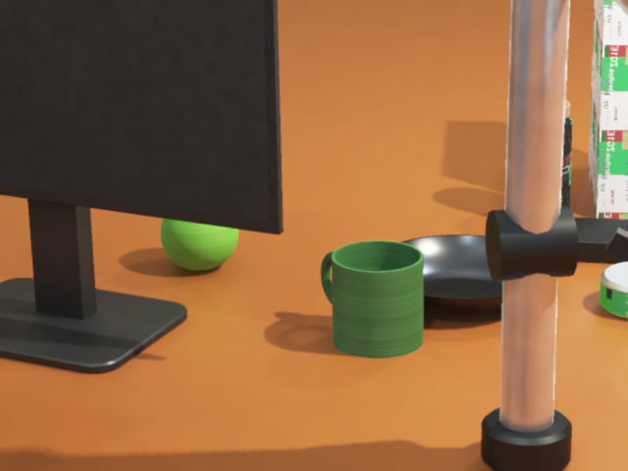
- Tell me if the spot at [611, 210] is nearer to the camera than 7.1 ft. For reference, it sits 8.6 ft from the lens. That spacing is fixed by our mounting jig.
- No
